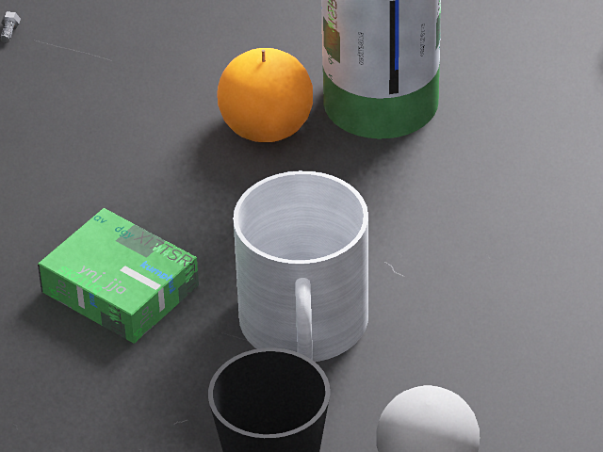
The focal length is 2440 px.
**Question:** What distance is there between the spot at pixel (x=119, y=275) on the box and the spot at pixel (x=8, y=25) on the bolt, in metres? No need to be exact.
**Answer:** 0.3

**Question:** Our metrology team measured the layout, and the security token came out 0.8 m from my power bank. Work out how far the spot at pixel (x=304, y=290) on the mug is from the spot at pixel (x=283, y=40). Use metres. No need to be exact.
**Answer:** 0.4

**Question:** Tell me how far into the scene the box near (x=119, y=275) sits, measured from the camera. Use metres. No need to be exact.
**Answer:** 1.7

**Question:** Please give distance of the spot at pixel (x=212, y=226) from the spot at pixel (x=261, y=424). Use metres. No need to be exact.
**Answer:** 0.2

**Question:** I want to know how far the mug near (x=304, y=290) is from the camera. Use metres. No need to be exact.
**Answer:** 1.6

